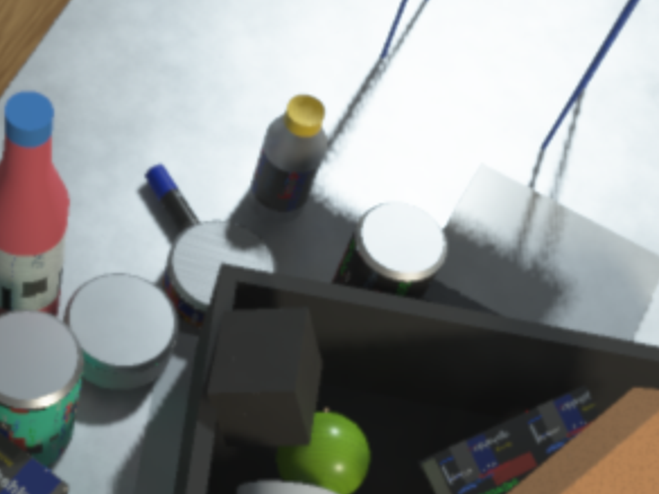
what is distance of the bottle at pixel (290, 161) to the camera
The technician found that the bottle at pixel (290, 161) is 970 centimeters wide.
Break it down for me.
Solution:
970 centimeters can't be right, so I'll go by the picture.
Actual size ≈ 4.5 cm
Edge pixels: (262, 148), (318, 167)
Size in the image = sqrt((318 - 262)^2 + (167 - 148)^2) = 59 px
Focal length ≈ 1340 px
Distance = focal length * actual size / size in the image = 1340 * 4.5 / 59 = 102.2 cm
